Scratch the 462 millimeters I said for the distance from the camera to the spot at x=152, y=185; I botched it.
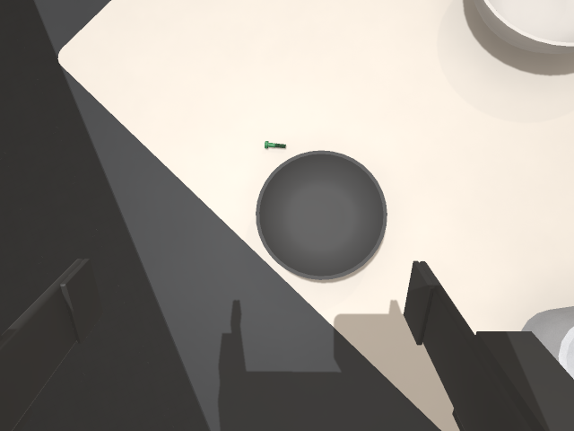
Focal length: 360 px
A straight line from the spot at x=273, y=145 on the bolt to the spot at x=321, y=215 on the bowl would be 76 millimeters long.
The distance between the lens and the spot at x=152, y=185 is 331 millimeters.
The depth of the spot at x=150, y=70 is 349 millimeters.
